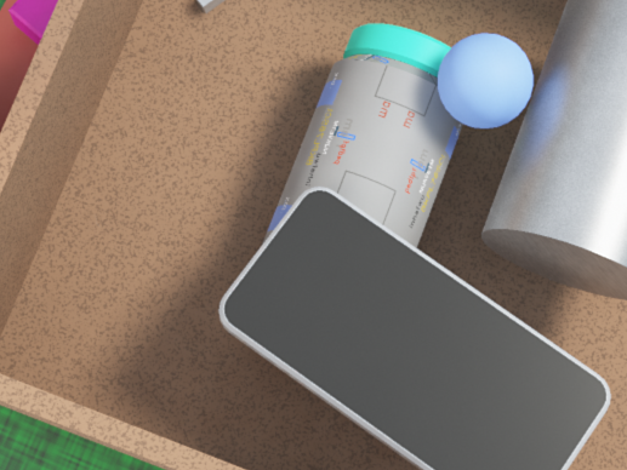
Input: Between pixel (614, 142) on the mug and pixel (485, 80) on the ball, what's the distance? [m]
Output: 0.058 metres.
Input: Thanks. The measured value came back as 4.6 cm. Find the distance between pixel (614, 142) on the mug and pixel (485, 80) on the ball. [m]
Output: 0.046 metres.
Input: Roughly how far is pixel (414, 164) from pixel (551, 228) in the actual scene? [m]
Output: 0.057 metres.
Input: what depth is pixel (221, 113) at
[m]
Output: 0.568 metres.
